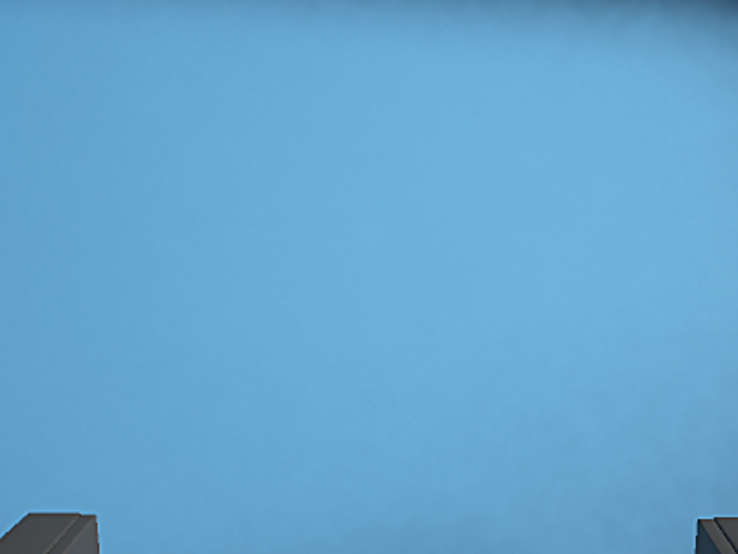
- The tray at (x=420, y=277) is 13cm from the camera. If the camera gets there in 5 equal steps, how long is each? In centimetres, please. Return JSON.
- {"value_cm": 2.6}
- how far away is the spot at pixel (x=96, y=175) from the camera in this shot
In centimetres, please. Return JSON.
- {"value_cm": 13.9}
